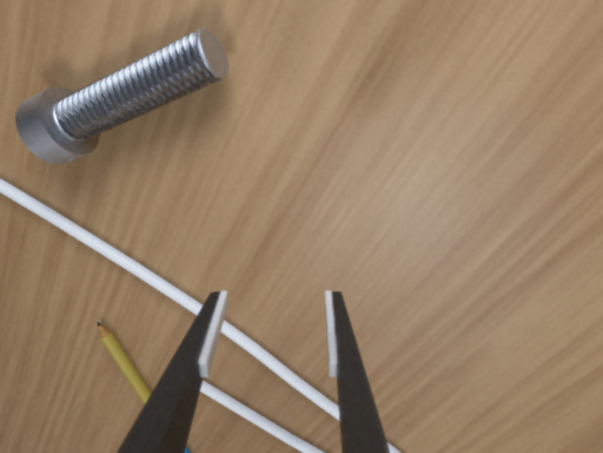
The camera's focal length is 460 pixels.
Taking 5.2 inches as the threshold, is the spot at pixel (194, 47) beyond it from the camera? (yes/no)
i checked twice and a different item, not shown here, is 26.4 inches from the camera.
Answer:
Yes.
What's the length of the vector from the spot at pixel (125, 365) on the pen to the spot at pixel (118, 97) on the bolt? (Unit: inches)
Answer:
7.1
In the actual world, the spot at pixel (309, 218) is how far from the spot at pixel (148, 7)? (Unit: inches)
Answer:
4.4
